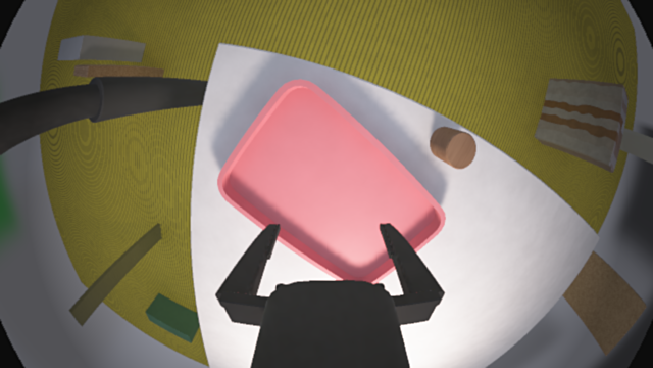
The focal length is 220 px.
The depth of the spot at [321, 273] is 0.34 m.
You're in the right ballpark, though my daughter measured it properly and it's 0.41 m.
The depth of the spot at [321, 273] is 0.41 m.
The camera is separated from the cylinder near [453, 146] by 0.26 m.
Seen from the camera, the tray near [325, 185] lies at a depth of 0.34 m.
